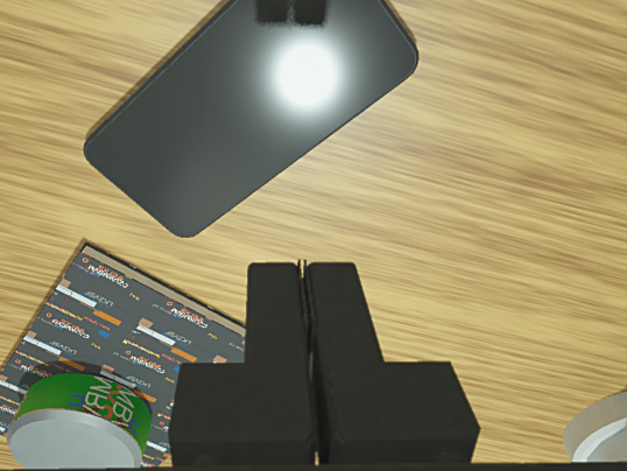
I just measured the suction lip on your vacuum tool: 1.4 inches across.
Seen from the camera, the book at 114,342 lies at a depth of 12.2 inches.
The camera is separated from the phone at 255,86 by 8.7 inches.
